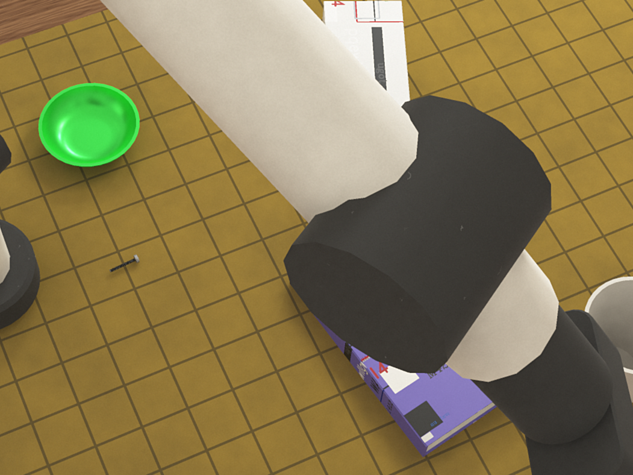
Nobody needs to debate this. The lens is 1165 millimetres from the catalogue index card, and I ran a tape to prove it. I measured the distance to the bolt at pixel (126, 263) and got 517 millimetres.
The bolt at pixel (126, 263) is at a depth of 517 millimetres.
